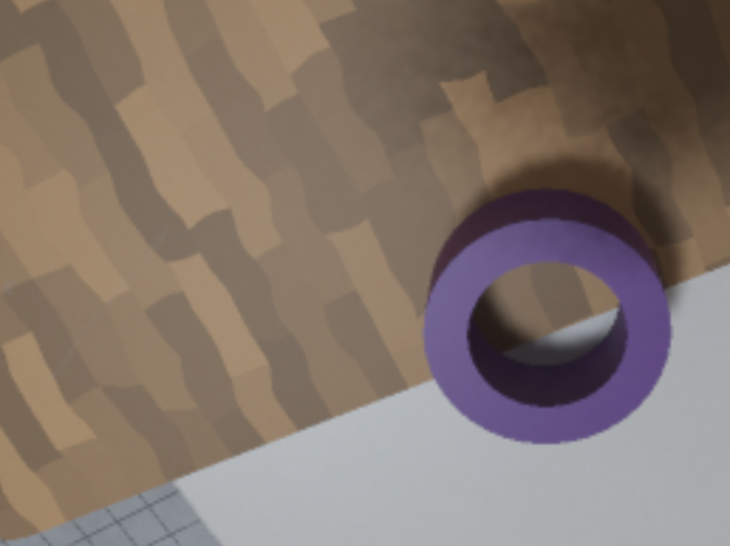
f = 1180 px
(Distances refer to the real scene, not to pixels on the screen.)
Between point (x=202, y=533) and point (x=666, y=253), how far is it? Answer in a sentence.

That's roughly 0.827 meters.

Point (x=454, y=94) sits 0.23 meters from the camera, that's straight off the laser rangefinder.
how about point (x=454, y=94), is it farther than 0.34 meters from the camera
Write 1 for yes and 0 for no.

0

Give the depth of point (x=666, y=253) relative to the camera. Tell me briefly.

0.237 meters.

